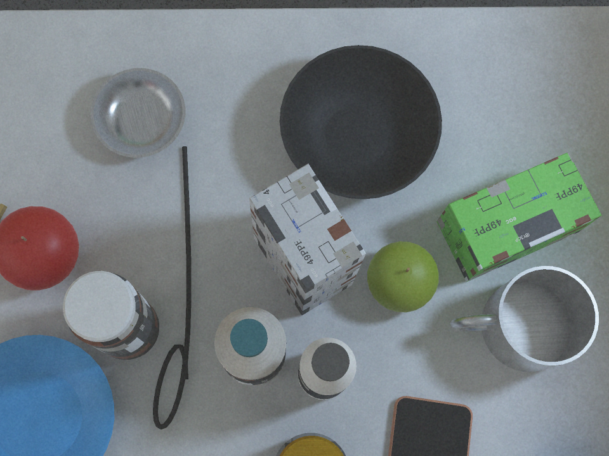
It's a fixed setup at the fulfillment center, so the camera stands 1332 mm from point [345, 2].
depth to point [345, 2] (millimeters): 1332
